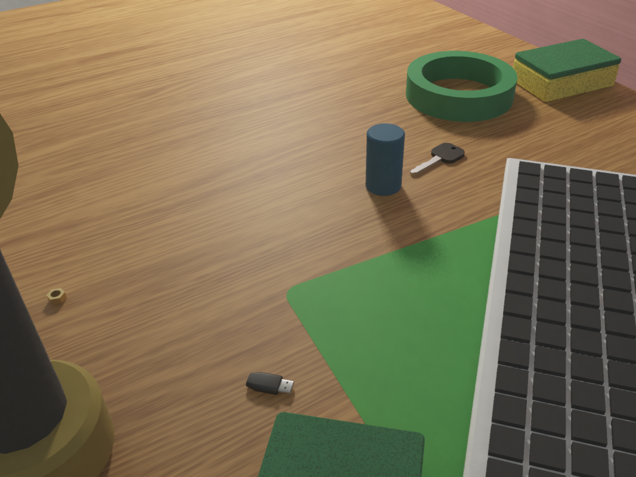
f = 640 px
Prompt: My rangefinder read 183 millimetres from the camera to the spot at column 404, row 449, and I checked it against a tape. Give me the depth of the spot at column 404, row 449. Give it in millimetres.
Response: 183 millimetres

